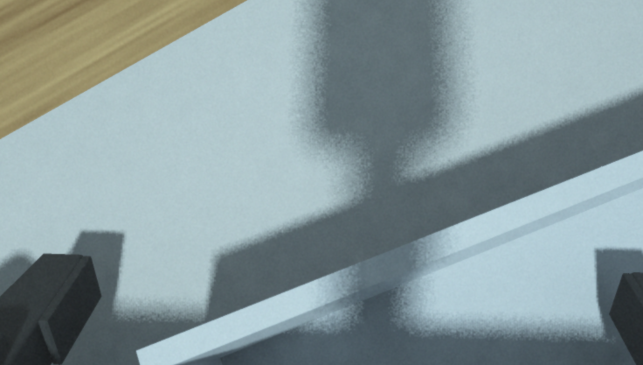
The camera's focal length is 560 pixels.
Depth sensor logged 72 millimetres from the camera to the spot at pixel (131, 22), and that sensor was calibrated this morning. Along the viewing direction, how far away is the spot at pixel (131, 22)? Depth: 72 millimetres.
